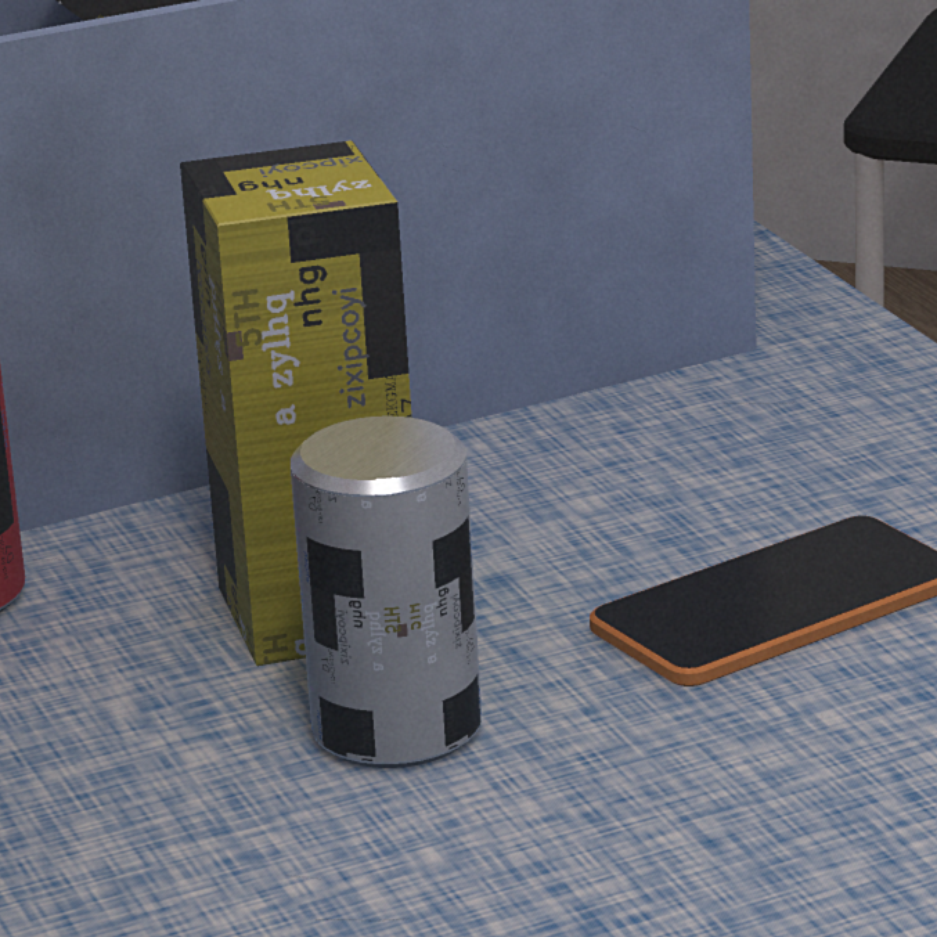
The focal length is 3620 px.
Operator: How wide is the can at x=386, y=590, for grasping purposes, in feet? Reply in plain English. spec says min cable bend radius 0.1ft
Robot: Measured across, the can at x=386, y=590 comes to 0.2ft.
